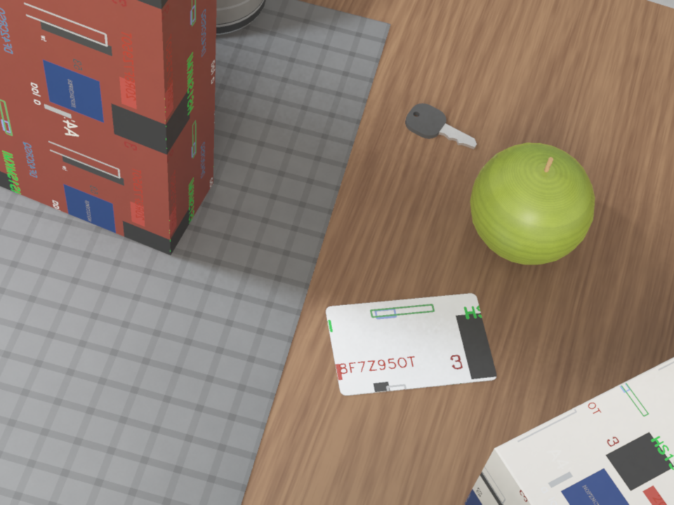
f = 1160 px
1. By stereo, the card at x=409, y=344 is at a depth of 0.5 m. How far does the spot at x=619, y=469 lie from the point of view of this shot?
approx. 0.417 m
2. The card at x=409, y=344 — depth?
0.5 m
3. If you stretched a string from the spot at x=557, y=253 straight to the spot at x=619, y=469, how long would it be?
approx. 0.117 m
